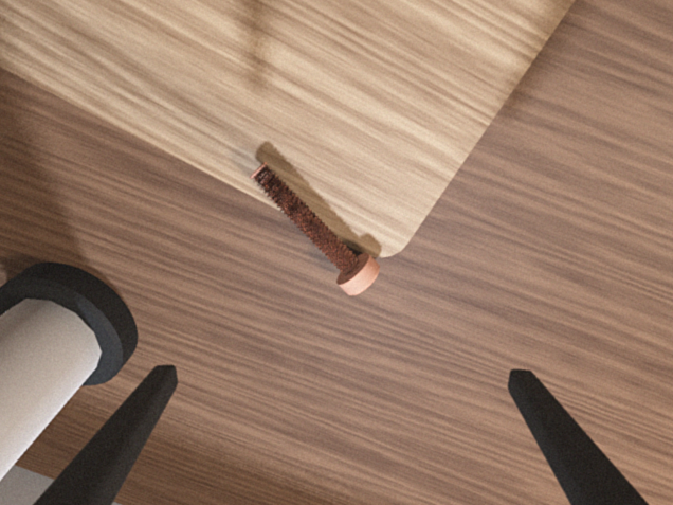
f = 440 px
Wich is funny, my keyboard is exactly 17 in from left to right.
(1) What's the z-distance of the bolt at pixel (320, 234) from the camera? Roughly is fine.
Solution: 9 in.
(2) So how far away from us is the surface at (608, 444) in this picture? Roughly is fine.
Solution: 11 in.
